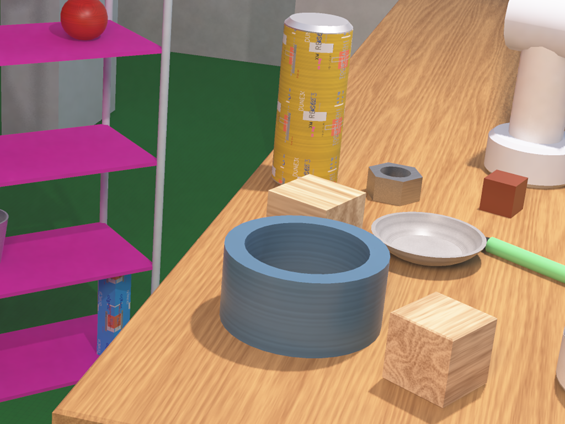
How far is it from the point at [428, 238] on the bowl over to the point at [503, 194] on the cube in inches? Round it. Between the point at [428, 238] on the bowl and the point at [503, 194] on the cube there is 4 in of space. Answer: 4
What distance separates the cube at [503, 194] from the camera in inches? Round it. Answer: 39
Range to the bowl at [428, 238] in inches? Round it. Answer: 36
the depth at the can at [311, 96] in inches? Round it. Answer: 38
